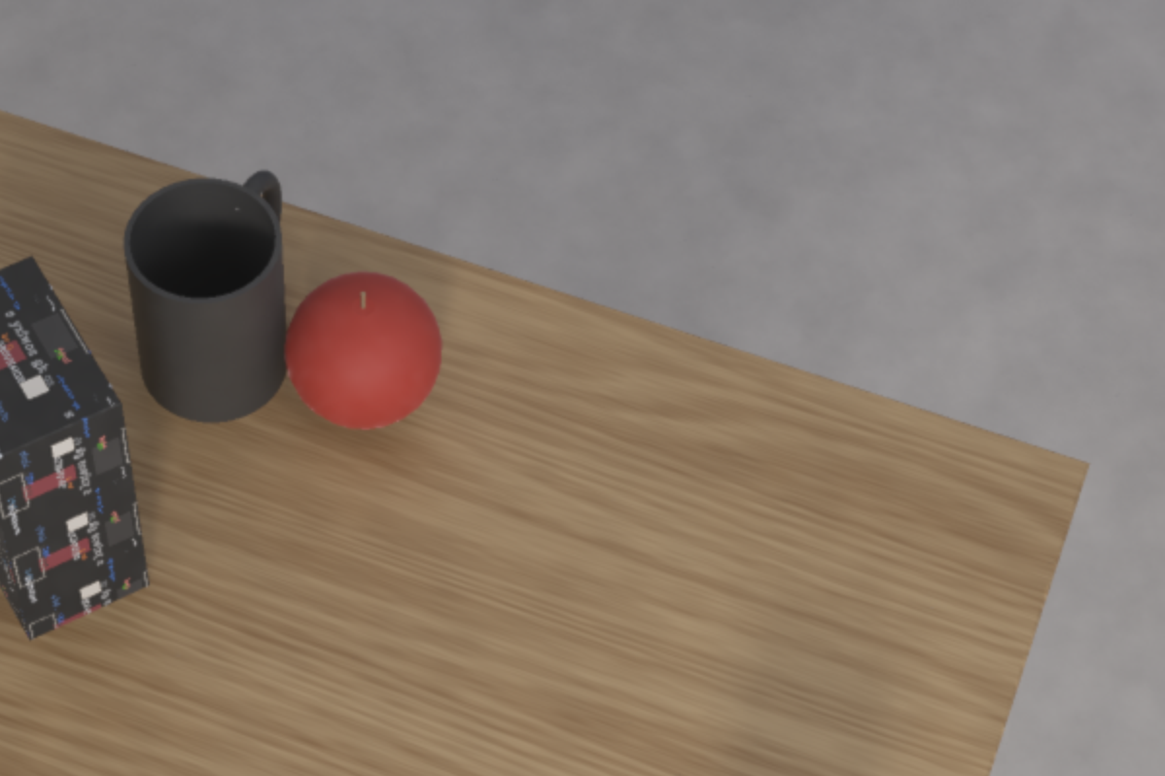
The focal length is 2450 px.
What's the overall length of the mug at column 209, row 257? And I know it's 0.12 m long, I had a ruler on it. 0.12 m
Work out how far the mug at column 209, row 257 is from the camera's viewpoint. 1.24 m
